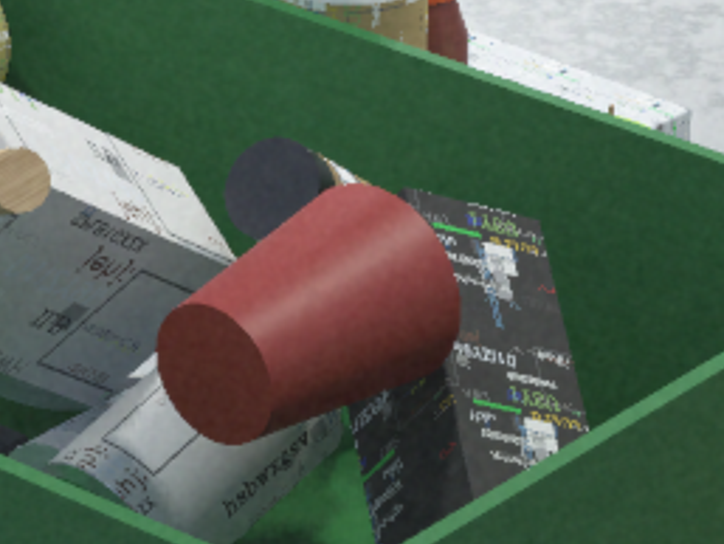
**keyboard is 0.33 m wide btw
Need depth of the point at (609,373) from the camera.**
Roughly 2.02 m

